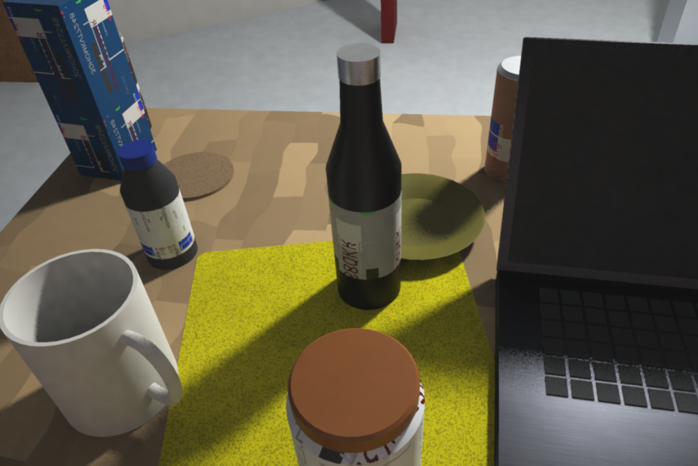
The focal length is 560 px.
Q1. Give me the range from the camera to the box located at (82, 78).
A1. Roughly 587 millimetres.

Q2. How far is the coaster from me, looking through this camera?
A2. Roughly 674 millimetres.

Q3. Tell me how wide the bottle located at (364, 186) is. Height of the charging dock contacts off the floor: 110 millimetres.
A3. Roughly 57 millimetres.

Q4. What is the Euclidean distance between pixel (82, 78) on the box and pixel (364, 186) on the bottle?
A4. Roughly 363 millimetres.

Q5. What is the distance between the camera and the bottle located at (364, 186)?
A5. Roughly 421 millimetres.

